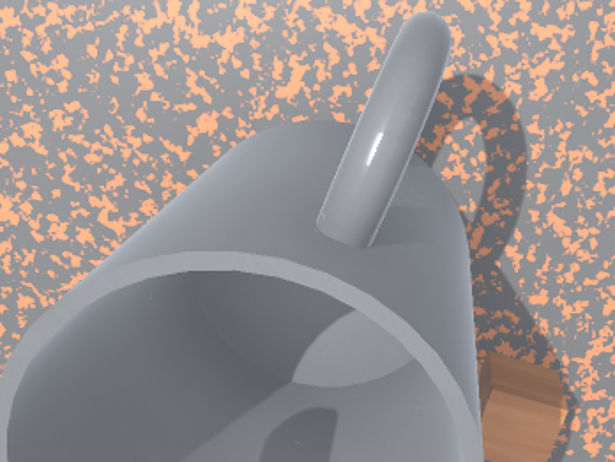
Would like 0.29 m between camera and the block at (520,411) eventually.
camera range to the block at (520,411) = 0.2 m.
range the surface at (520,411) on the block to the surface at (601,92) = 0.09 m.
